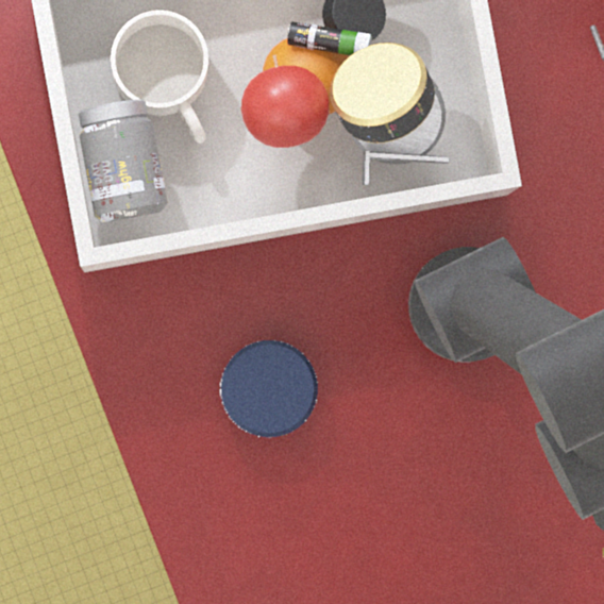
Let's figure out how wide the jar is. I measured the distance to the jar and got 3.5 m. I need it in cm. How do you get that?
Distance from the camera = 350.0 cm (from the question)
Edges: (86, 167), (158, 153)
Span in the image = √((158 − 86)² + (167 − 153)²) = 73 px
Focal length ≈ 3380 px
Real span = distance from the camera × span in the image ÷ focal length = 350.0 × 73 ÷ 3380 = 7.6 cm
